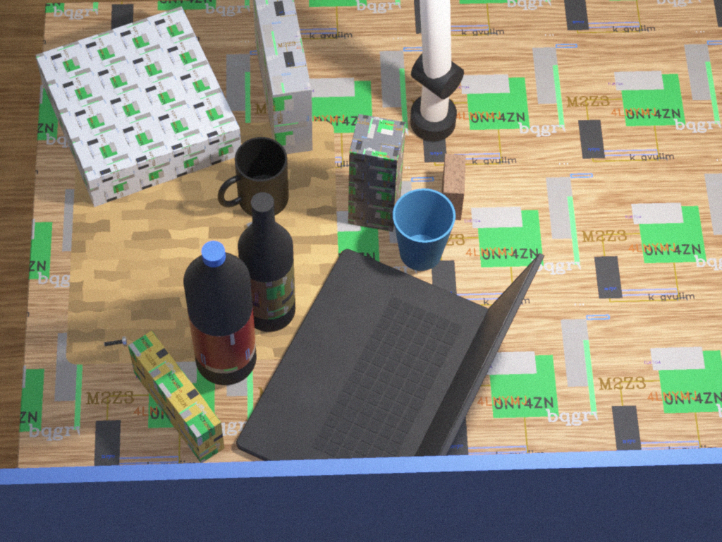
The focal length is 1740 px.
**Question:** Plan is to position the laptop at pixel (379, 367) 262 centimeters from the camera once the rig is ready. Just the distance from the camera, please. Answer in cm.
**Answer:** 248 centimeters

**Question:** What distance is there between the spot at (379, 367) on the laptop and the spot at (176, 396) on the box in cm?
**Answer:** 30 centimeters

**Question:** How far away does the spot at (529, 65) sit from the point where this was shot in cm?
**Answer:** 275 centimeters

